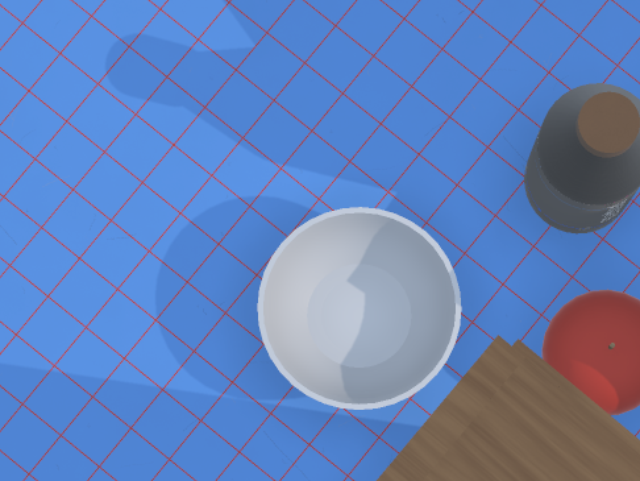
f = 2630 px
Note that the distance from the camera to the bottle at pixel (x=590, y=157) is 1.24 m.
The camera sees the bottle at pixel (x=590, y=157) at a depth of 1.24 m.
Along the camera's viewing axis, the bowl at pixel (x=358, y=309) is 1.37 m out.
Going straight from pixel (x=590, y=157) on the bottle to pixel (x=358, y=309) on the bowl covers 0.19 m.
